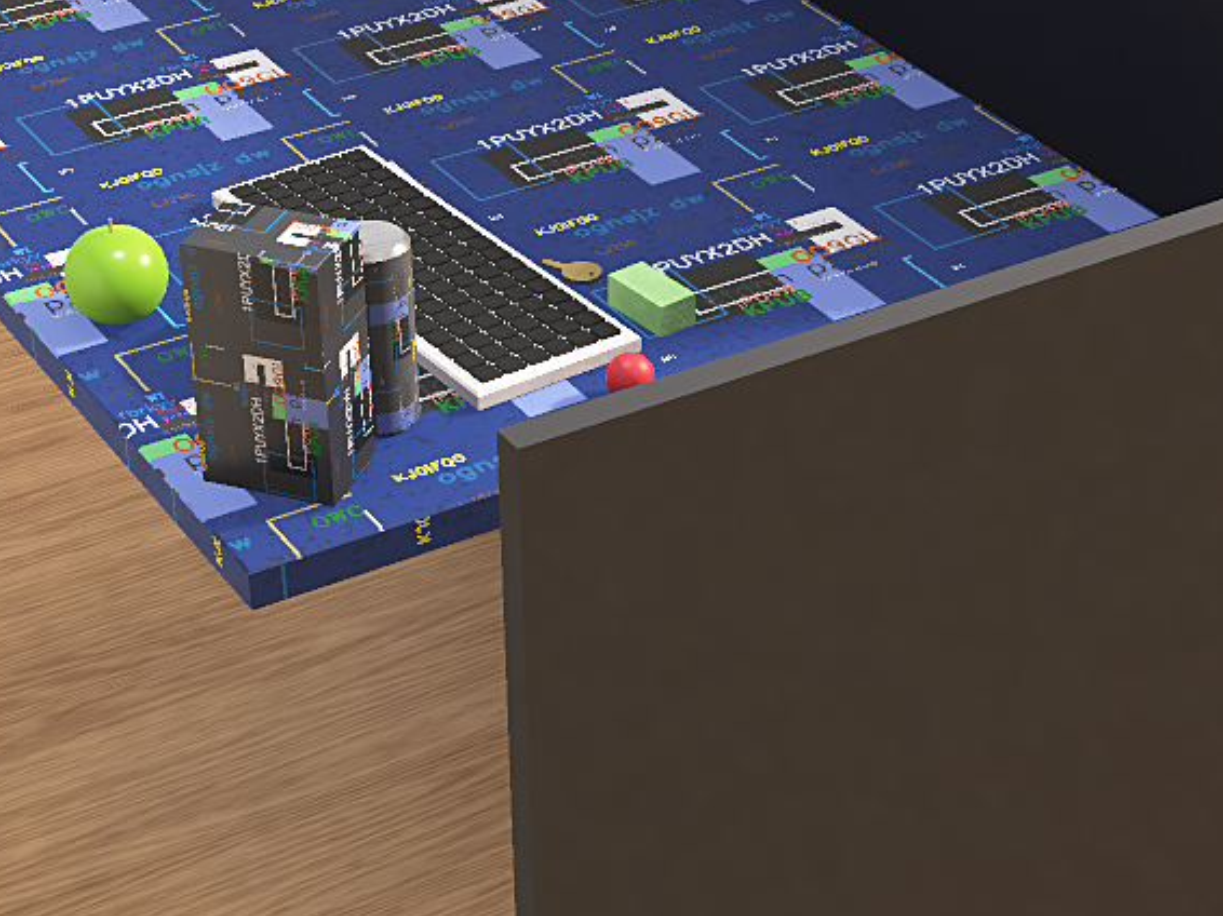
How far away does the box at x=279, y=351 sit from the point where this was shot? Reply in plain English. I'd estimate 1.82 m.
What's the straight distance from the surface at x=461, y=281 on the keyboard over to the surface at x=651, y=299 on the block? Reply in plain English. Approximately 0.14 m.
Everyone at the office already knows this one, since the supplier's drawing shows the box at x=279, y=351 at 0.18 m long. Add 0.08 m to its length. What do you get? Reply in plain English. That comes to 0.26 m.
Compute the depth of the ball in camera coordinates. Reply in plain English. Depth: 1.94 m.
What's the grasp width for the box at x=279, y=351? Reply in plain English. 0.11 m
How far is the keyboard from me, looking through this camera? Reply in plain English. That's 2.06 m.
